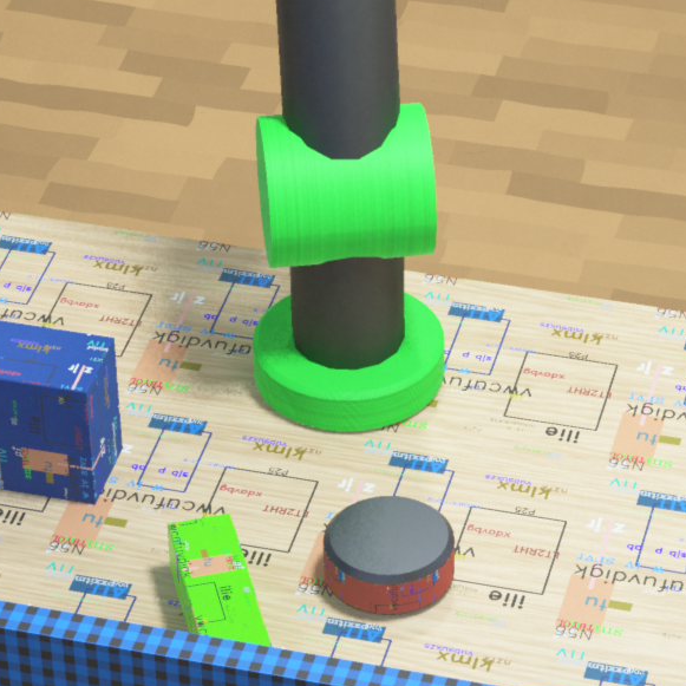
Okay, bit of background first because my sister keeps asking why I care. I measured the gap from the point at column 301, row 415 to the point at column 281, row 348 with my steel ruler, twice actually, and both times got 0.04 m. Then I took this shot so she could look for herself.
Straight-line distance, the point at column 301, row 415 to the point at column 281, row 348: 0.04 m.
